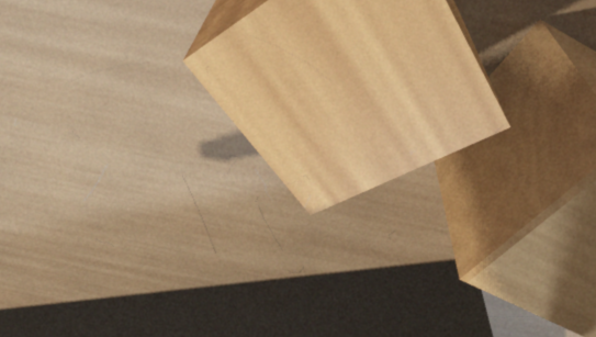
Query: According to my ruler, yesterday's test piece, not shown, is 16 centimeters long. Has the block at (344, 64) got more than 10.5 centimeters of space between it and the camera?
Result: No
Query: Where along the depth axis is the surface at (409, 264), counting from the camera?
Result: Roughly 15.9 centimeters
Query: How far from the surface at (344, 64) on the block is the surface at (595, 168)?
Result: Roughly 4 centimeters
